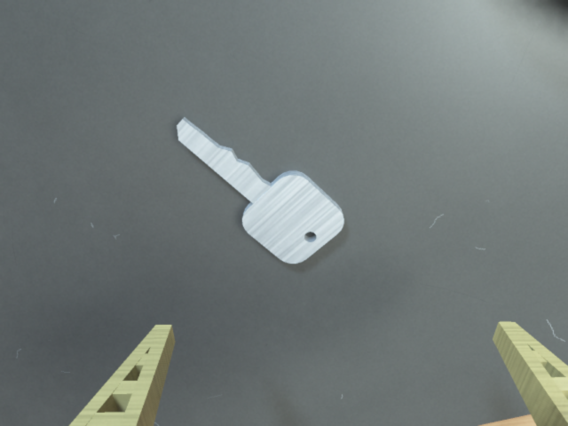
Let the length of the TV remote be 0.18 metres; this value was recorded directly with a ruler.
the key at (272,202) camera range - 0.13 metres
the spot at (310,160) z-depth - 0.12 metres
